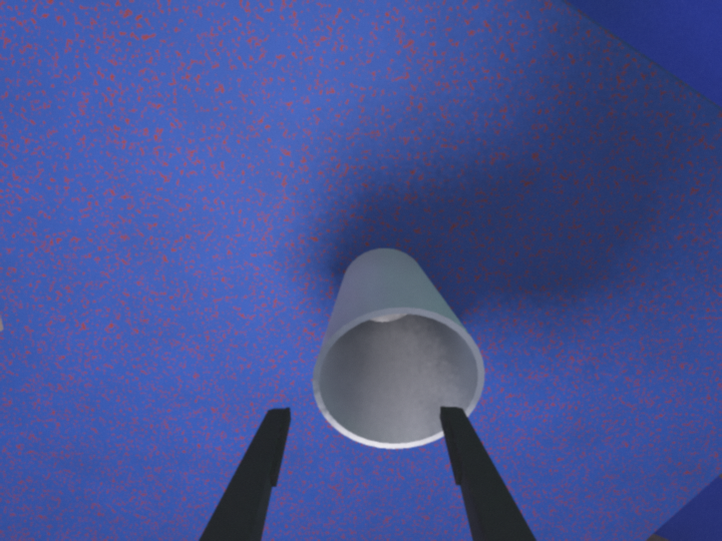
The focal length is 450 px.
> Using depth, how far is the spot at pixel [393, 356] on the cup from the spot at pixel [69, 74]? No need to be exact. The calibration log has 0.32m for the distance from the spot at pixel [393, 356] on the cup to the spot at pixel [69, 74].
0.32m
